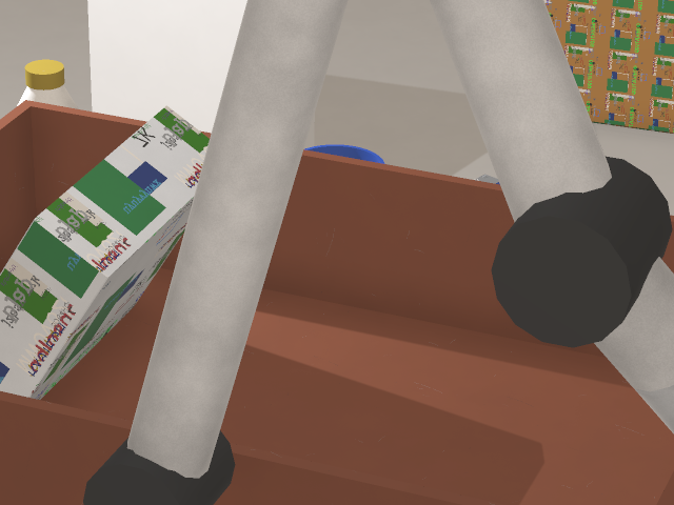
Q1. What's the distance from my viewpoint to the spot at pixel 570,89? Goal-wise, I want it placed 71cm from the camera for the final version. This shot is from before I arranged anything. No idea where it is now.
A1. 100.4cm.

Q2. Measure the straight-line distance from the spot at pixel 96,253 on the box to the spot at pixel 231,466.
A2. 25.2cm.

